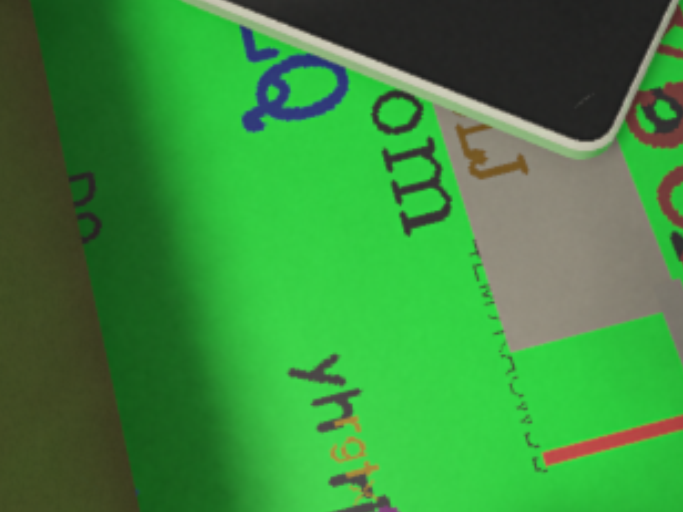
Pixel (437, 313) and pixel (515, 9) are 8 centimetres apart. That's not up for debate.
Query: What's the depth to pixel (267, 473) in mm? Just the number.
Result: 138
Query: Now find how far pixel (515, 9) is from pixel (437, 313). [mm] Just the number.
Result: 80
